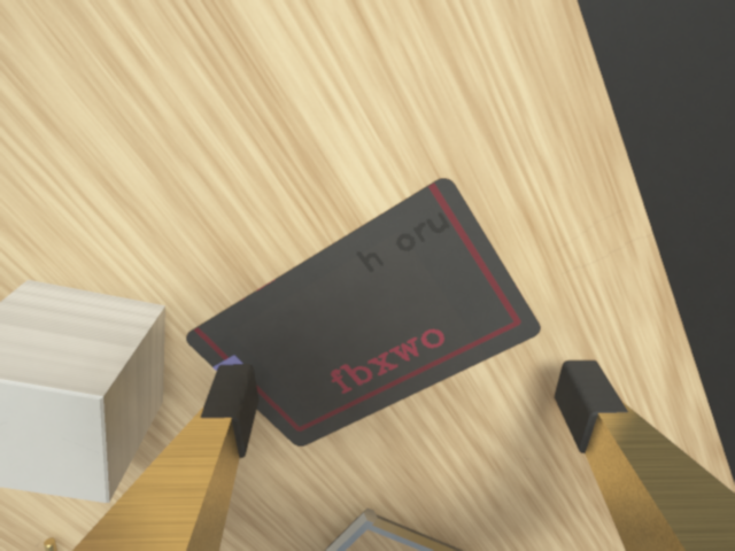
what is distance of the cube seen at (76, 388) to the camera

around 0.104 meters

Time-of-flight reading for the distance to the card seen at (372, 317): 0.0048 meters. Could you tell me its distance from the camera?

0.0048 meters can't be right. It looks like about 0.134 meters.

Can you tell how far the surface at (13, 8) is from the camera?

around 0.099 meters

